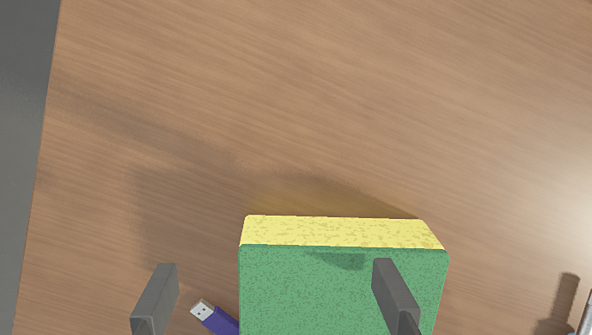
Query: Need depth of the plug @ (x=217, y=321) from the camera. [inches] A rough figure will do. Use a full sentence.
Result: The plug @ (x=217, y=321) has a depth from the camera of 10 inches.
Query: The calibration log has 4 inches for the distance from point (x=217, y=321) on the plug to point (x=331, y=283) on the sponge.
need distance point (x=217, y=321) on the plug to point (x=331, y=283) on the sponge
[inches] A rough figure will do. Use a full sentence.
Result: The distance from point (x=217, y=321) on the plug to point (x=331, y=283) on the sponge is 4 inches.
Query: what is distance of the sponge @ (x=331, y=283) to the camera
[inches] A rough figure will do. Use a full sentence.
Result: Measured from the camera, the sponge @ (x=331, y=283) is 8 inches away.
